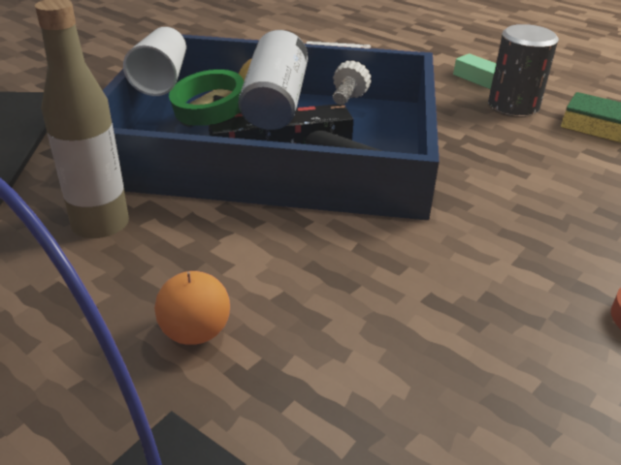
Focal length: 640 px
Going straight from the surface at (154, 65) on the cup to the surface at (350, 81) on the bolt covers 0.26m.
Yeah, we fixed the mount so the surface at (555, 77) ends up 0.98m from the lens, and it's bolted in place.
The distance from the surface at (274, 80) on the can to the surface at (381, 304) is 0.27m.
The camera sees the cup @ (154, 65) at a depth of 0.81m.
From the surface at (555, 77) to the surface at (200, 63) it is 0.53m.
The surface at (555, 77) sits 0.98m from the camera.
